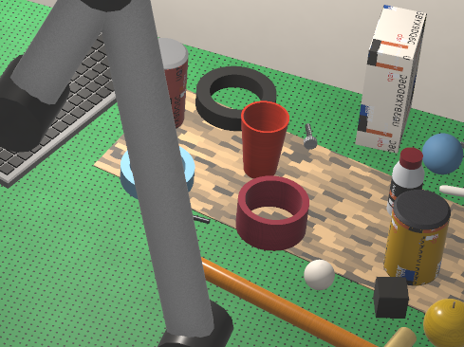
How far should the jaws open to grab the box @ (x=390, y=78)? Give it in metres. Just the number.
0.07
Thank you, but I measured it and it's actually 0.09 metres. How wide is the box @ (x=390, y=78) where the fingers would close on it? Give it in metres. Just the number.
0.09
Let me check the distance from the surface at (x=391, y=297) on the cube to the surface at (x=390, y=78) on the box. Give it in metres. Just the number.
0.45
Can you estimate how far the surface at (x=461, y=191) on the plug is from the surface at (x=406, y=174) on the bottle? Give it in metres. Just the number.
0.16
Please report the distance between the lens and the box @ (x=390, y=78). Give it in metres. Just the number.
3.71
